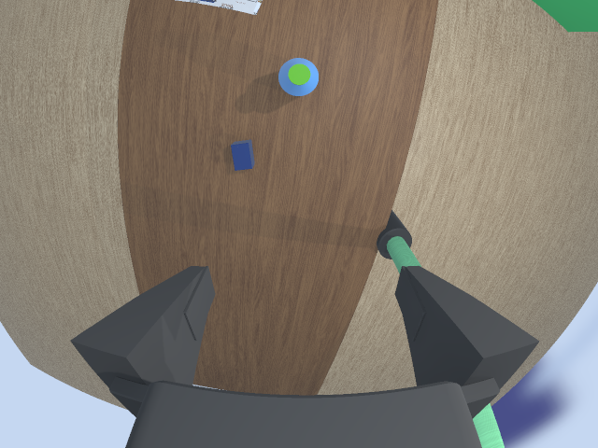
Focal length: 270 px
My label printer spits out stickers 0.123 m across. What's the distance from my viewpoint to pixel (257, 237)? about 0.637 m
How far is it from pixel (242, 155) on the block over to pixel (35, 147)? about 1.939 m
